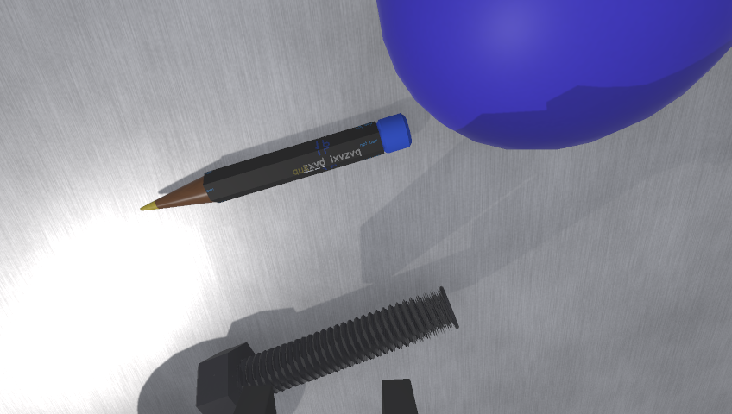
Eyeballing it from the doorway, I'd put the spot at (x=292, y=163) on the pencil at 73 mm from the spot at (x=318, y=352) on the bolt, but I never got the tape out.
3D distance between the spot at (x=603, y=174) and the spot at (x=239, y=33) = 126 mm
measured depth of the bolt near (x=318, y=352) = 127 mm
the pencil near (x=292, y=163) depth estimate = 108 mm
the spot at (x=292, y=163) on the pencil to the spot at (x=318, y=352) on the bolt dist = 67 mm
